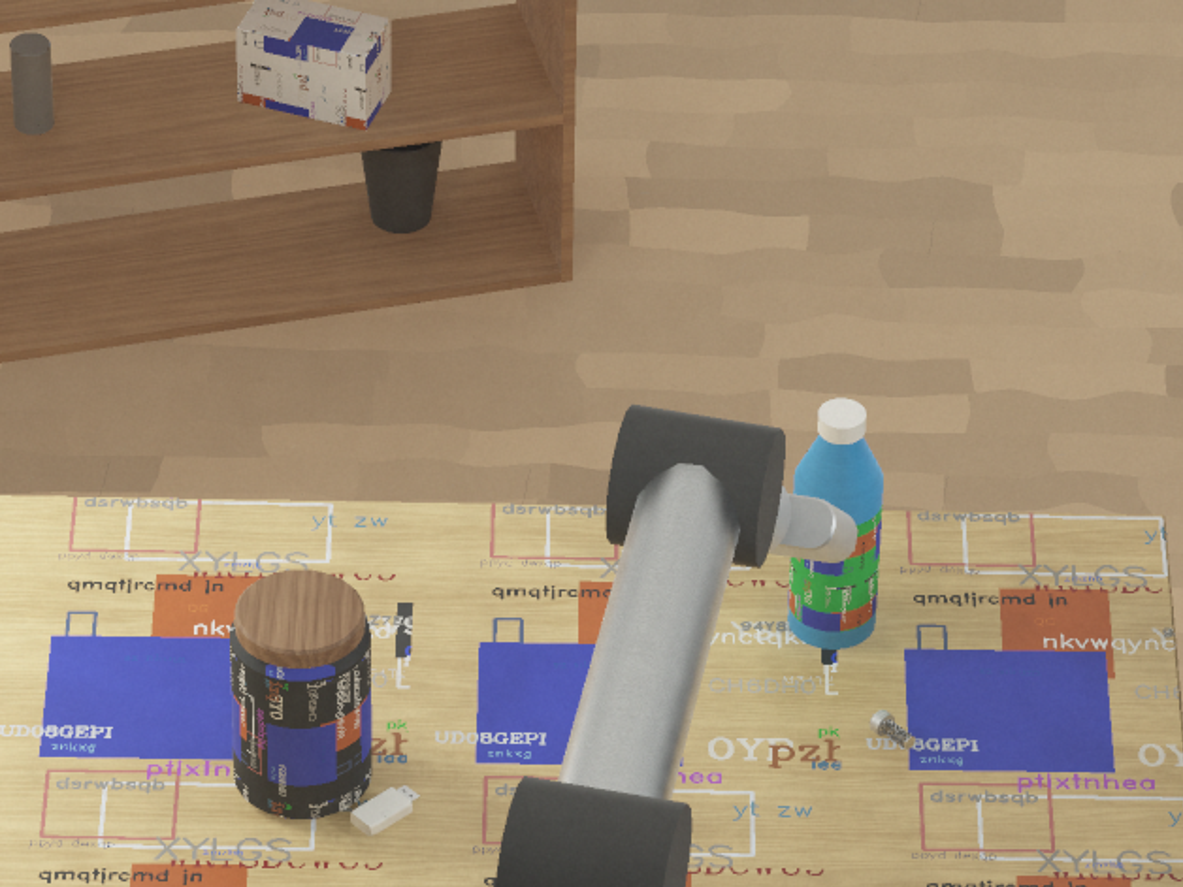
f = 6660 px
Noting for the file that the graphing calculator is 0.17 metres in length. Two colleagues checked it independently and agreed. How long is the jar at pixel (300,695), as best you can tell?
around 0.16 metres
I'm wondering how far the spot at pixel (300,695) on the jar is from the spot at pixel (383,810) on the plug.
around 0.11 metres
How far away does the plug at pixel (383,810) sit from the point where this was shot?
around 4.12 metres
